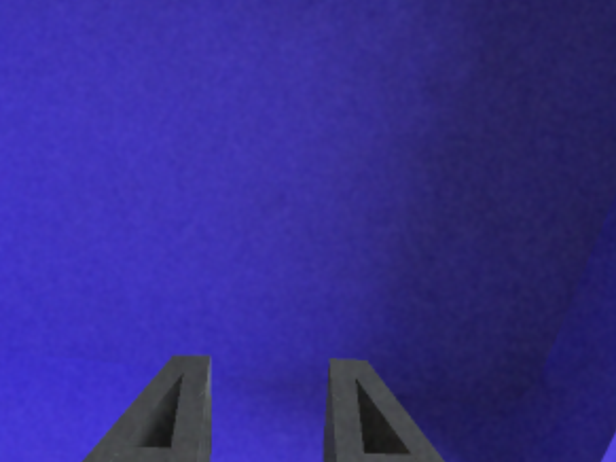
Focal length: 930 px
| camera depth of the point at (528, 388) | 8.2 inches |
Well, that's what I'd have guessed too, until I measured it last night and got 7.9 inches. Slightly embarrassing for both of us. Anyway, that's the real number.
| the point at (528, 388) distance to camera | 7.9 inches |
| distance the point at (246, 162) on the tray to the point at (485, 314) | 2.3 inches |
